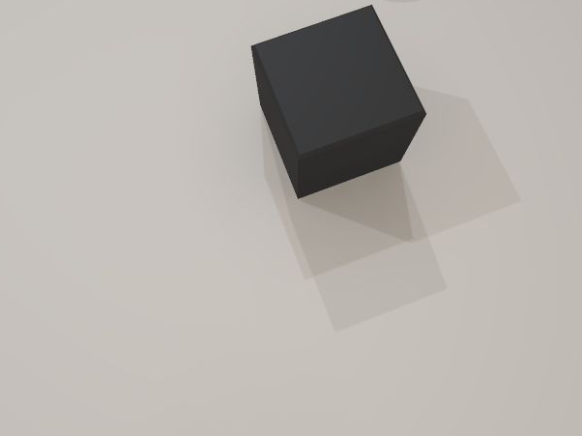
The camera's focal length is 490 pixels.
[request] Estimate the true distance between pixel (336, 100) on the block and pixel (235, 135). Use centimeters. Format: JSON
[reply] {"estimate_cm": 4.9}
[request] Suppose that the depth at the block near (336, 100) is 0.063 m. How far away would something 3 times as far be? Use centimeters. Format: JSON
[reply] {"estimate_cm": 18.9}
